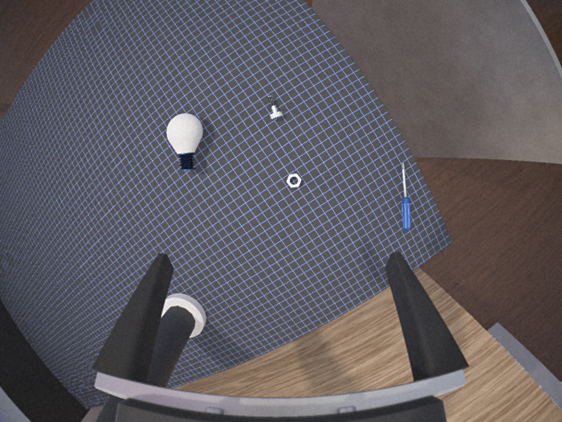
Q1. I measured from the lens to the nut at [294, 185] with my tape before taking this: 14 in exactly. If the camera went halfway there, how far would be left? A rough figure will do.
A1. That would be 7 in.

